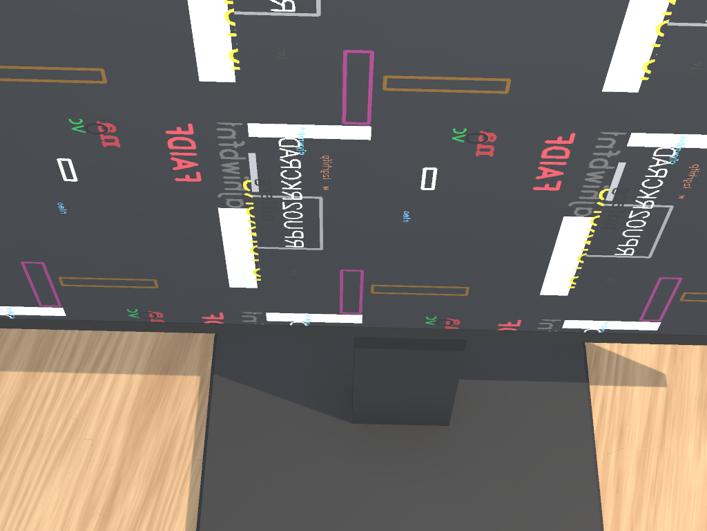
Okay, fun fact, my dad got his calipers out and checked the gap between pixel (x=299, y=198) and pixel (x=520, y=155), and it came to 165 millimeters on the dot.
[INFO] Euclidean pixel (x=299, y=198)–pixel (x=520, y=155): 165 millimeters
